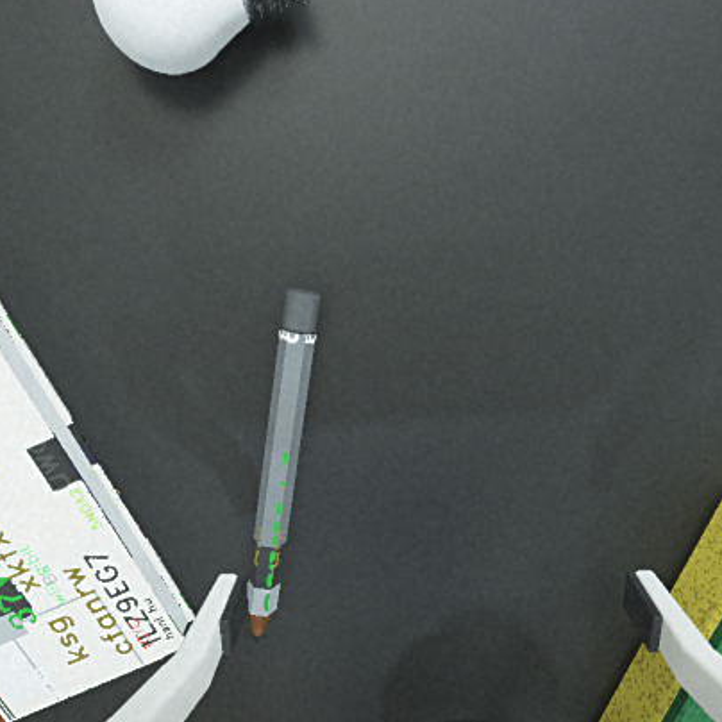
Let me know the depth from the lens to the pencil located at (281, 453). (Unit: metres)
Approx. 0.172 m
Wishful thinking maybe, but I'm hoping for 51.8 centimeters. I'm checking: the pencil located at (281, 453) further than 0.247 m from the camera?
No
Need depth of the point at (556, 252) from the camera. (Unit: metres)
Approx. 0.17 m
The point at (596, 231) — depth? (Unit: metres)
Approx. 0.168 m
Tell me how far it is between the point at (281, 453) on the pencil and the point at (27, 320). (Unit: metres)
Approx. 0.075 m
